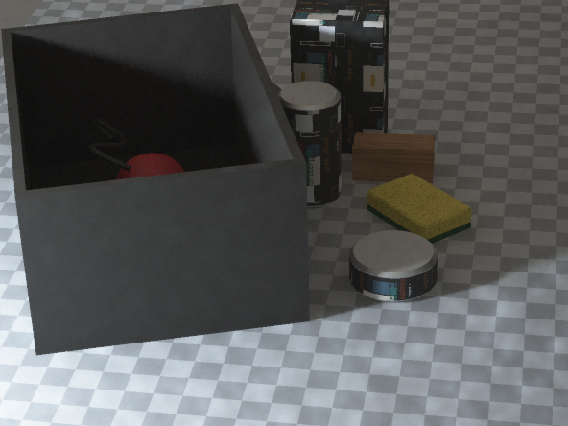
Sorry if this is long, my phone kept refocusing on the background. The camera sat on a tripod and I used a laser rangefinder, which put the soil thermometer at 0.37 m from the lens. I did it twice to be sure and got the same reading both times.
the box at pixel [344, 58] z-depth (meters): 1.72
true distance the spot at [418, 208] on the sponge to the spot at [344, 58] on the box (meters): 0.21
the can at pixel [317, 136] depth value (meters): 1.63
